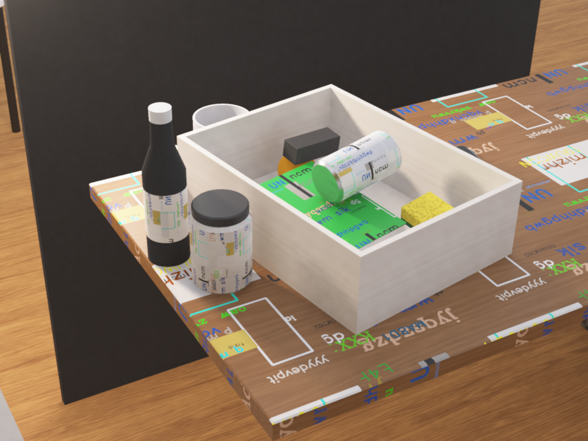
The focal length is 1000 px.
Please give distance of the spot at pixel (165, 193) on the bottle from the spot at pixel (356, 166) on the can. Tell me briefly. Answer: It's about 0.27 m.
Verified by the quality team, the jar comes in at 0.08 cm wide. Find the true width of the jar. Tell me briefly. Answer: That 0.08 cm doesn't fit this picture. I'd estimate 0.08 m.
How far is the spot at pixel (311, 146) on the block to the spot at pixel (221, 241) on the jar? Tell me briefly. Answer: 0.29 m or so.
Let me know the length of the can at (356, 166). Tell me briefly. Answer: I'd say 0.13 m.
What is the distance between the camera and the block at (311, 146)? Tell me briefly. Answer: It's 1.52 m away.
